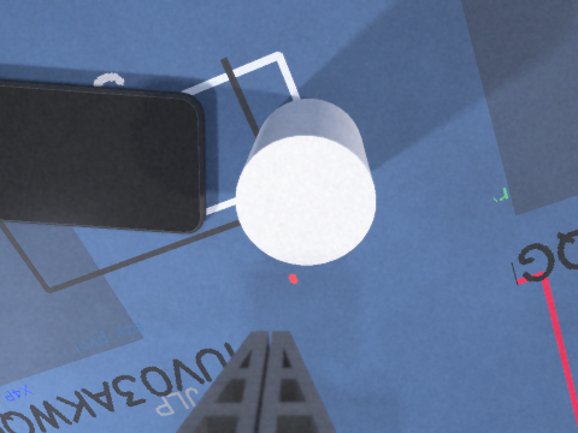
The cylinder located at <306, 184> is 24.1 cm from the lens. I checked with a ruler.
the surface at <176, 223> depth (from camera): 33.5 cm.
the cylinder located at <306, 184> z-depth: 24.1 cm.
